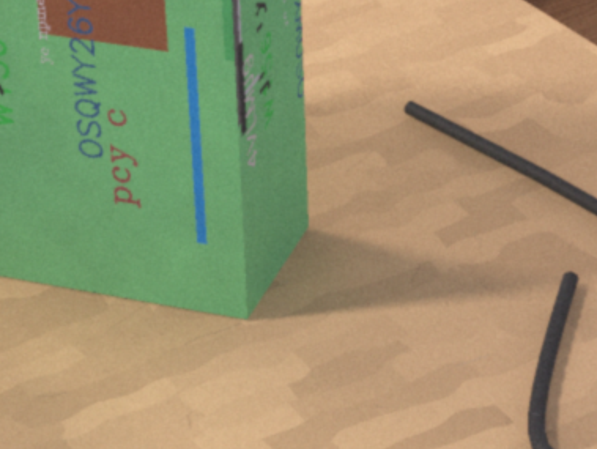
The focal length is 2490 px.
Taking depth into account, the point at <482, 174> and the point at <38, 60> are 183 mm apart.
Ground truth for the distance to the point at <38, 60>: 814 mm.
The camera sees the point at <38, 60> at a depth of 814 mm.
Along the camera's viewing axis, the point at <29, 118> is 828 mm out.
